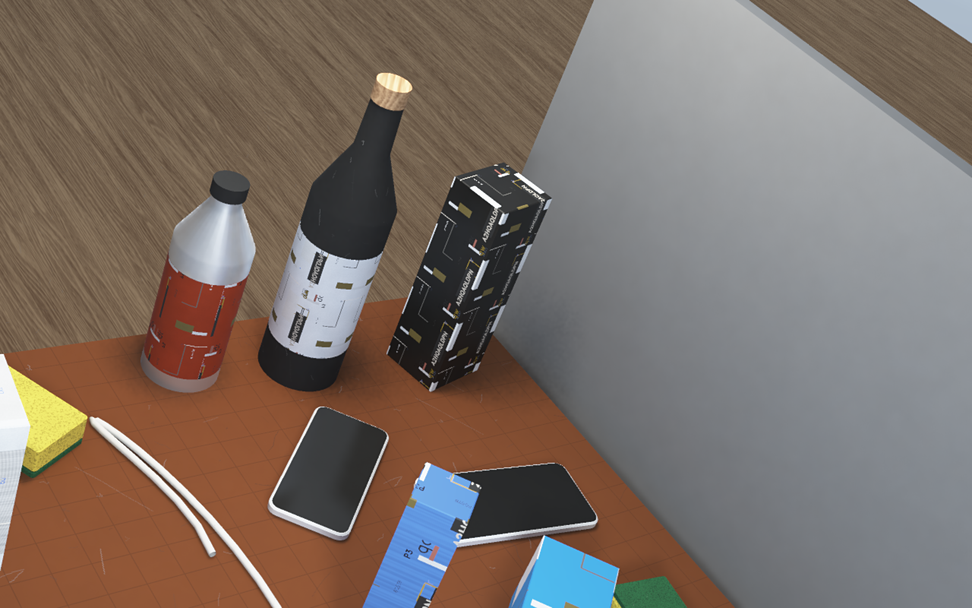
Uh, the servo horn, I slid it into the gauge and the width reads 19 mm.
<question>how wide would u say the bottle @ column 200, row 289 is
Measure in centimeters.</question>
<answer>Close to 6.6 cm.</answer>
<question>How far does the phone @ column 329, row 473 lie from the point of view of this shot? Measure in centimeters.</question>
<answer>I'd say 113.1 cm.</answer>
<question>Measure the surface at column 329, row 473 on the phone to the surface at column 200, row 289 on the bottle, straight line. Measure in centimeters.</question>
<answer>Roughly 18.7 cm.</answer>
